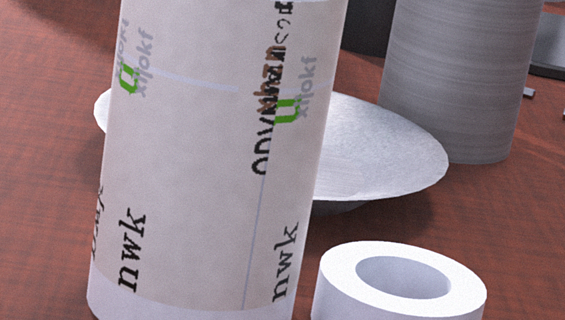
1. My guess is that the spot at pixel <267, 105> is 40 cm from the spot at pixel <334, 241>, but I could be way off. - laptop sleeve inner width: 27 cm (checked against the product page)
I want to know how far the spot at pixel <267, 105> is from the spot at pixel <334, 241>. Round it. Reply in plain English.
A straight line from the spot at pixel <267, 105> to the spot at pixel <334, 241> would be 13 cm long.
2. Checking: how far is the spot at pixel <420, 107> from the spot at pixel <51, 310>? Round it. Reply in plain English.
As the crow flies, the spot at pixel <420, 107> to the spot at pixel <51, 310> is 24 cm.
